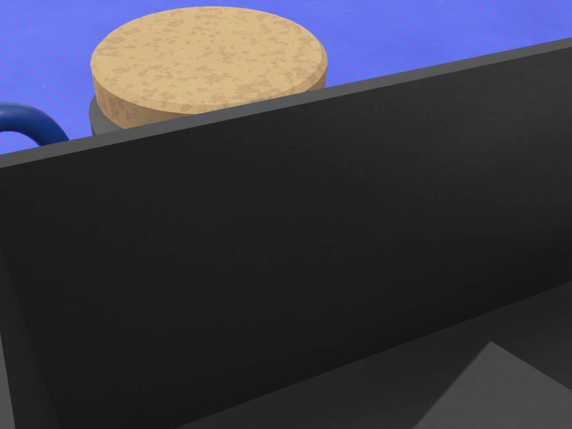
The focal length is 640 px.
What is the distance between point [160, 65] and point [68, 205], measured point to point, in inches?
2.9 inches
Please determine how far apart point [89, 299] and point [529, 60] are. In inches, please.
5.5 inches
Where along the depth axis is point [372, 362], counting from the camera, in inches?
9.6 inches
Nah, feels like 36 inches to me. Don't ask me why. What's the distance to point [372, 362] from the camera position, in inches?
9.6 inches
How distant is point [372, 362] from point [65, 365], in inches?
4.6 inches
